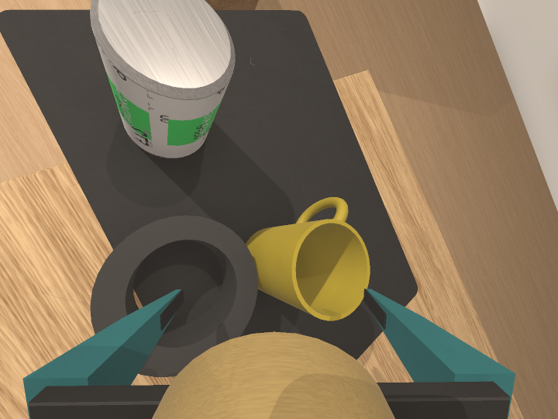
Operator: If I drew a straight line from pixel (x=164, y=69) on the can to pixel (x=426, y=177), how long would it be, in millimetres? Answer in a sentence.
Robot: As the crow flies, pixel (x=164, y=69) on the can to pixel (x=426, y=177) is 2285 mm.
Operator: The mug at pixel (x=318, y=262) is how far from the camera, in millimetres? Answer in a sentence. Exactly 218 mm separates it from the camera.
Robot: Measured from the camera, the mug at pixel (x=318, y=262) is 218 mm away.
